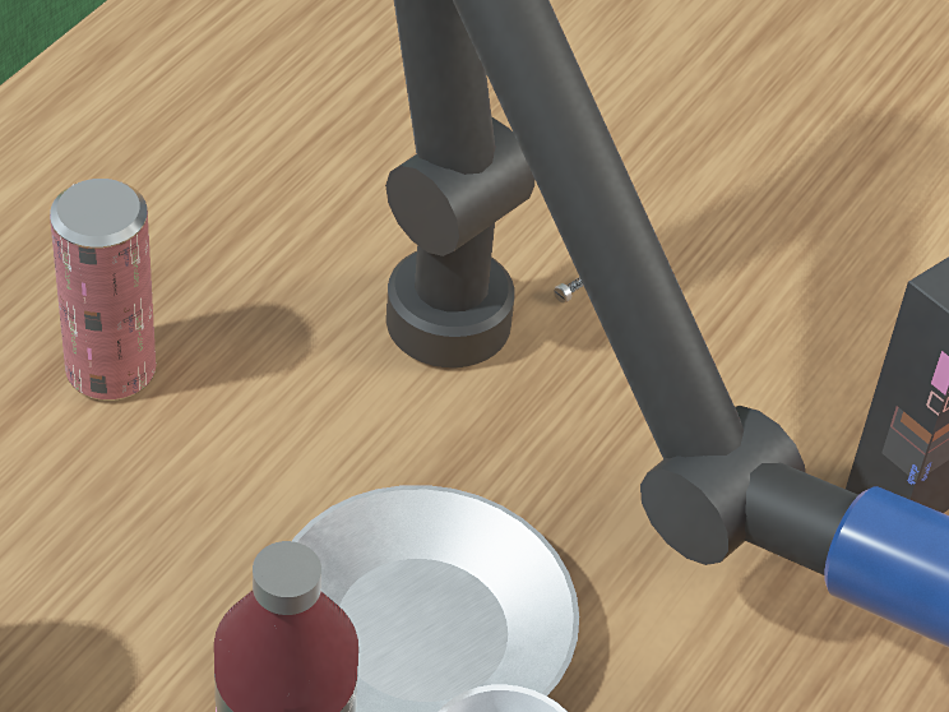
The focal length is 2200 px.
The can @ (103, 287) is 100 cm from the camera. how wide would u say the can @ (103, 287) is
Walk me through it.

Depth = 100.0 cm (given)
Edge pixels: (58, 292), (151, 286)
Span in the image = √((151 - 58)² + (292 - 286)²) = 93 px
True span = depth · span in the image / focal length = 100.0 · 93 / 2200 = 4.2 cm
